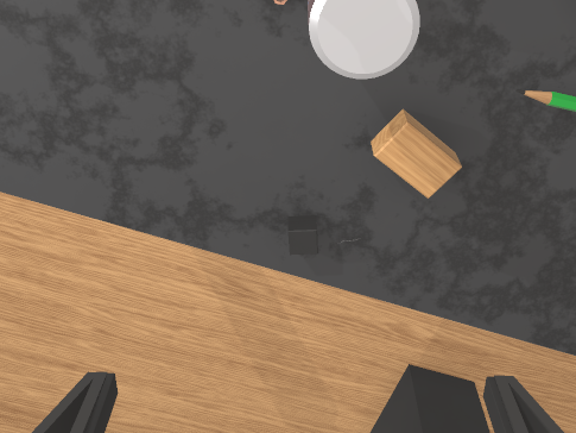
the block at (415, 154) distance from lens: 46.4cm
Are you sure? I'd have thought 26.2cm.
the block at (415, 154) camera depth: 46.4cm
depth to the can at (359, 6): 30.5cm
